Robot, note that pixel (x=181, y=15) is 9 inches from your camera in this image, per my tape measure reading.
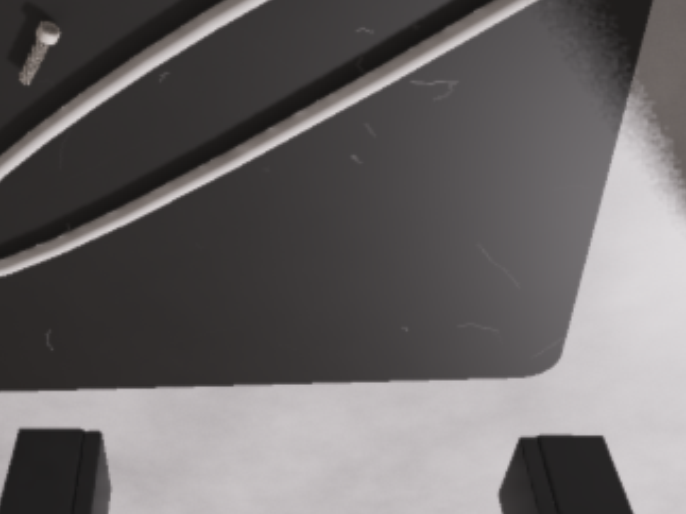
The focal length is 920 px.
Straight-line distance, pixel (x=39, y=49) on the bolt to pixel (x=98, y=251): 3 inches.
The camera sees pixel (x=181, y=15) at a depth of 9 inches.
